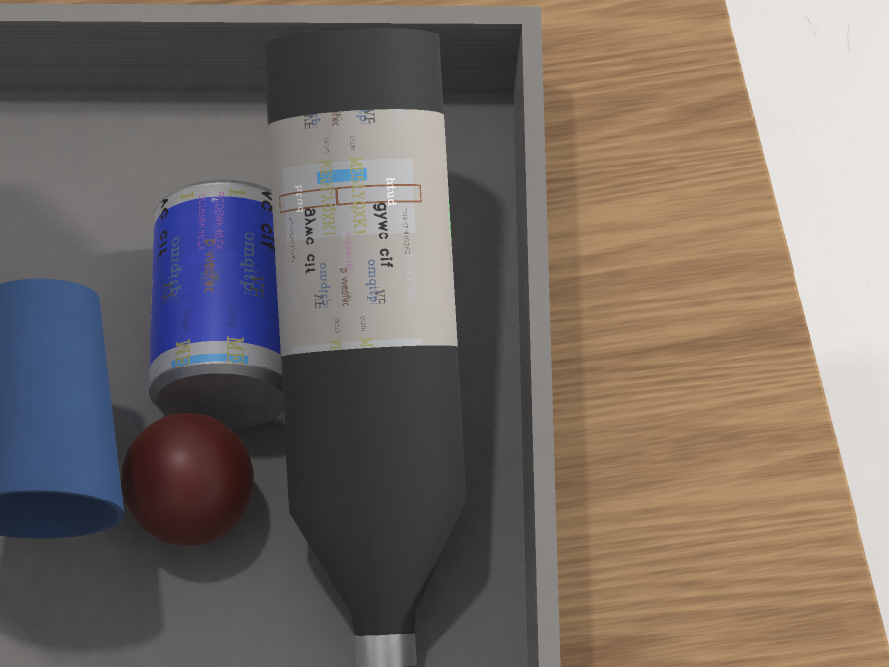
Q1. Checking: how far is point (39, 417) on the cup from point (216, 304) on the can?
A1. 0.13 meters.

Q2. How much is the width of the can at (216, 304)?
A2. 0.06 meters.

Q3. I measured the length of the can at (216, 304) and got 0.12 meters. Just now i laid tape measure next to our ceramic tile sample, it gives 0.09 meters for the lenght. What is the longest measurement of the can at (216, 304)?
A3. 0.12 meters.

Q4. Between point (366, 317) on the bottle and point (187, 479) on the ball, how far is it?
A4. 0.12 meters.

